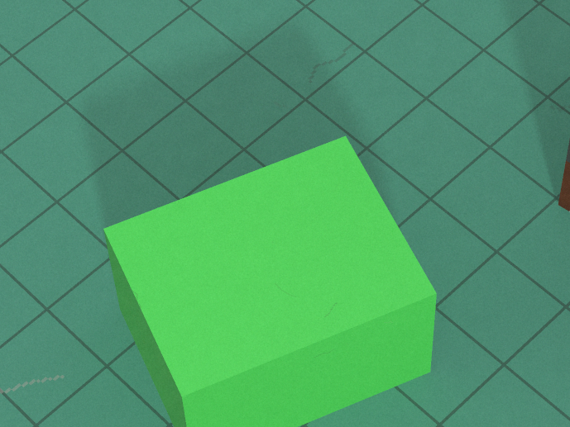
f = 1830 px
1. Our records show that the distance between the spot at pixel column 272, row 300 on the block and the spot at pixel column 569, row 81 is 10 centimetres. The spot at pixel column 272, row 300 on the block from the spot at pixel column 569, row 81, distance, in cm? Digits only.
10
